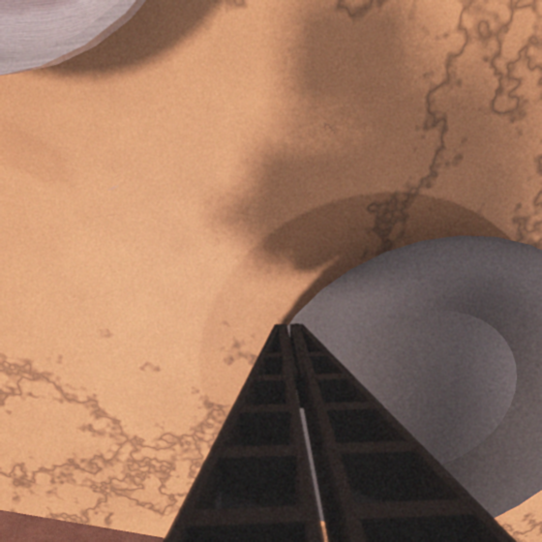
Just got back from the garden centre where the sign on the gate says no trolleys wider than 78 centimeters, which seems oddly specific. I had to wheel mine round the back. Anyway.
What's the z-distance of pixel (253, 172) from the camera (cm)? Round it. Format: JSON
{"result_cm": 14}
